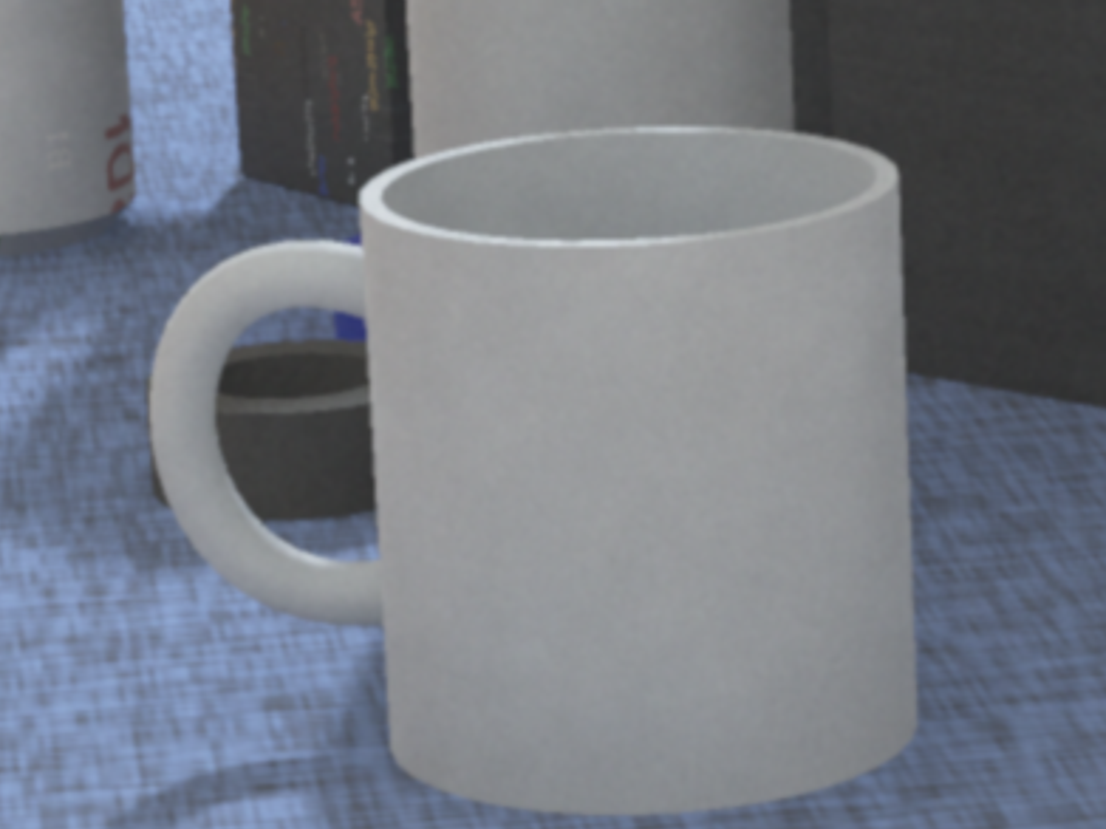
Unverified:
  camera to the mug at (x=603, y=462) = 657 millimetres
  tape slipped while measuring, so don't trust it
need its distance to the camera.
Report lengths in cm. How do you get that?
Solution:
True span: about 11.4 cm
Opposite edges: (164, 487), (905, 461)
Apparent span = sqrt((905 - 164)^2 + (487 - 461)^2) = 741 px
Focal length: about 6090 px
Depth = focal length * true span / apparent span = 6090 * 11.4 / 741 = 93.7 cm
